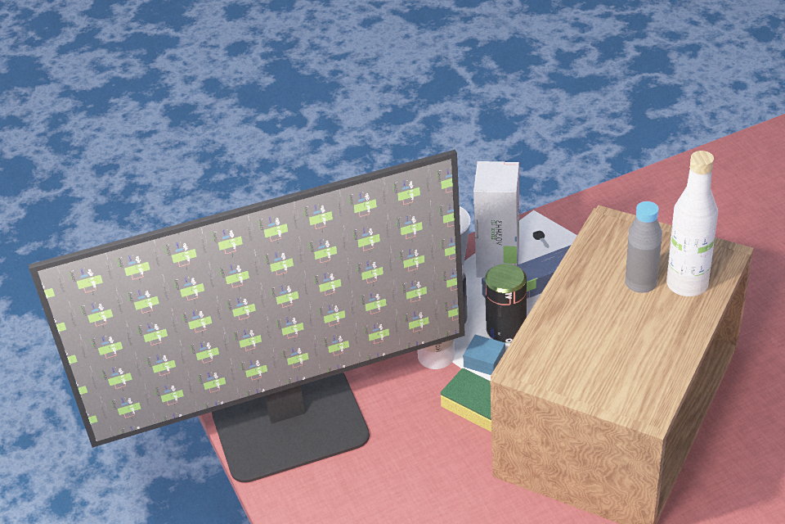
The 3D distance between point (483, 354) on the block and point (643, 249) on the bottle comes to 36 cm.
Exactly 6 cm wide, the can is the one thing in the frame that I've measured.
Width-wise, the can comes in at 6 cm.
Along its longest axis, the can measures 12 cm.
